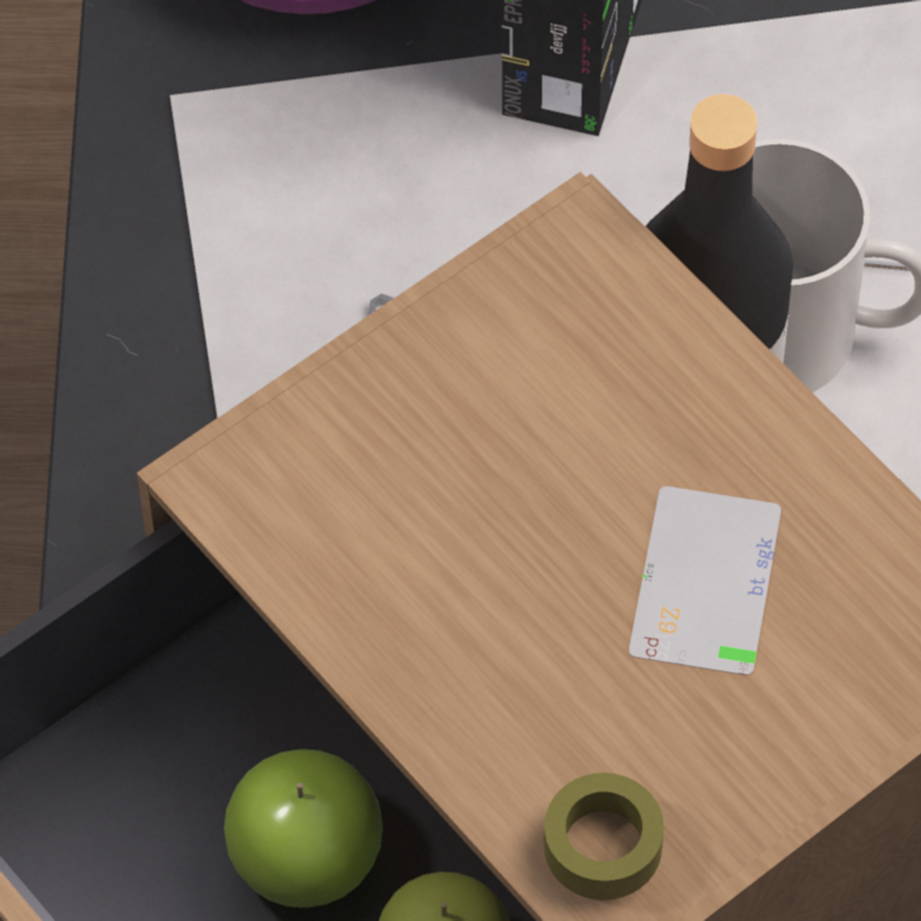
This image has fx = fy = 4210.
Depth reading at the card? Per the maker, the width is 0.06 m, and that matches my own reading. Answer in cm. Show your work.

Physical size: about 6.0 cm (as stated)
Edges: (645, 570), (767, 591)
Apparent size = sqrt((767 - 645)^2 + (591 - 570)^2) = 124 px
Depth = focal length * physical size / apparent size = 4210 * 6.0 / 124 = 203.7 cm
